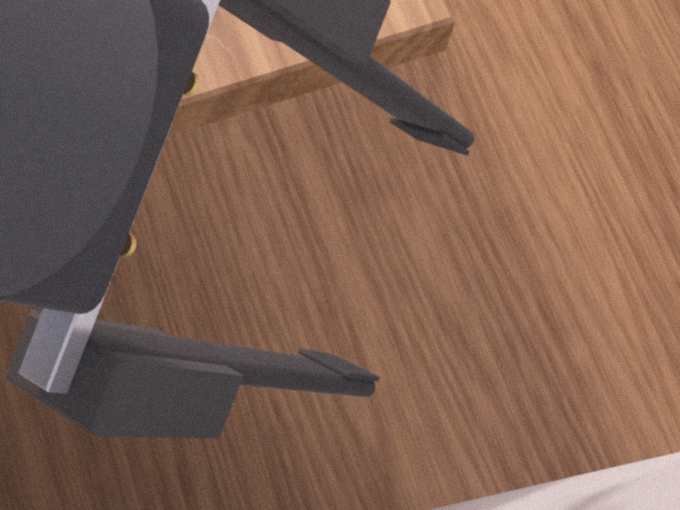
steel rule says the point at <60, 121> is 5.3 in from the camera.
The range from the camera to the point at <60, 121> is 5.3 in.
